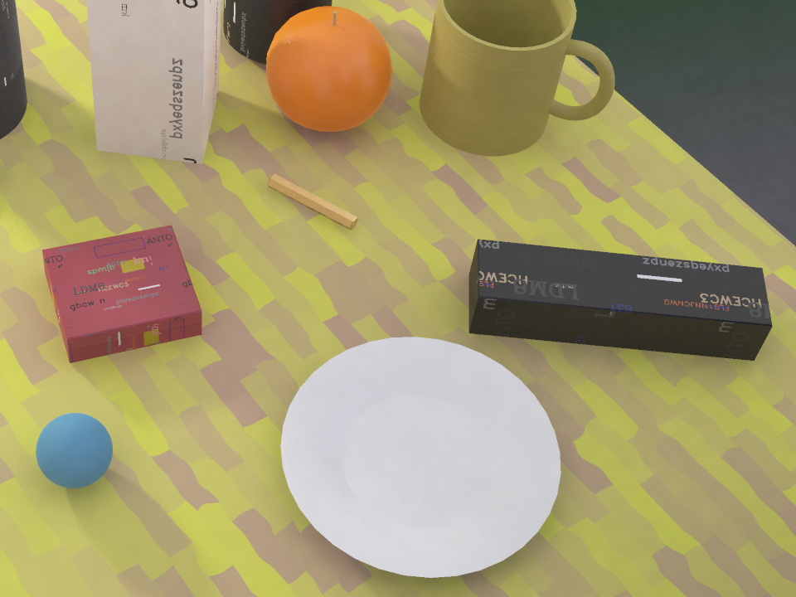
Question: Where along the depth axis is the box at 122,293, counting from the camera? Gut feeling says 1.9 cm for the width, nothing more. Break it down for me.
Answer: True span ≈ 7.9 cm
Opposite edges: (54, 306), (189, 277)
Apparent span = √((189 − 54)² + (306 − 277)²) = 138 px
Focal length ≈ 1400 px
Depth = focal length × true span ÷ apparent span = 1400 × 7.9 ÷ 138 = 80.1 cm
